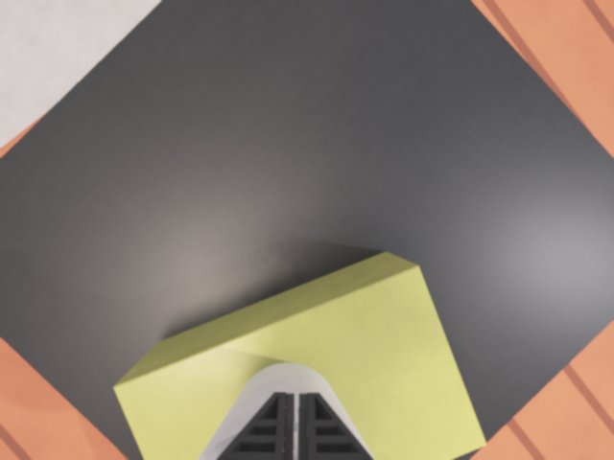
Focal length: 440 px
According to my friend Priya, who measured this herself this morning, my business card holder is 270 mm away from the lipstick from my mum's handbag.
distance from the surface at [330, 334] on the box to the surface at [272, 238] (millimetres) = 90
